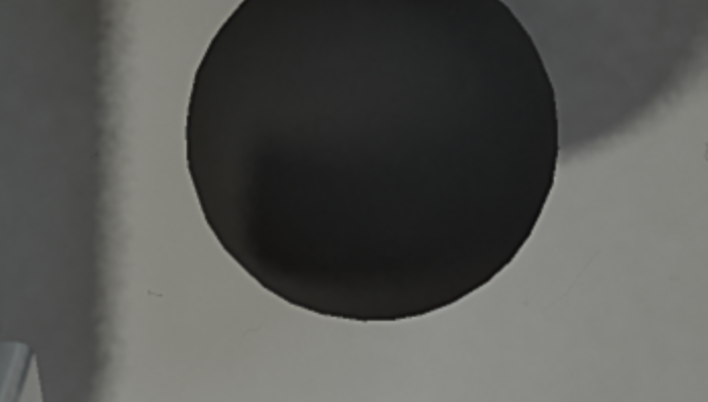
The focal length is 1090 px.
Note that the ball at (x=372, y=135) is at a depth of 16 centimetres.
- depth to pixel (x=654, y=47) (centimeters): 22.4
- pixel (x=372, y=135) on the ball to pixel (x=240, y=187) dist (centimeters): 2.4
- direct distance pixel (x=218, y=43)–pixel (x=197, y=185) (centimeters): 2.4
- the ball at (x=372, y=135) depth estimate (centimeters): 16
